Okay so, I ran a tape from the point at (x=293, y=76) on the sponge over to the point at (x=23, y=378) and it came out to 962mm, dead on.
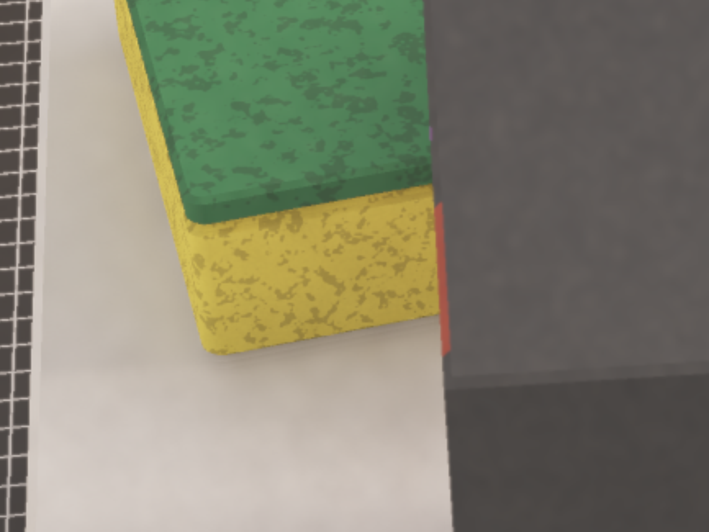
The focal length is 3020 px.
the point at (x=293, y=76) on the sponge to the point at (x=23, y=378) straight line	962mm
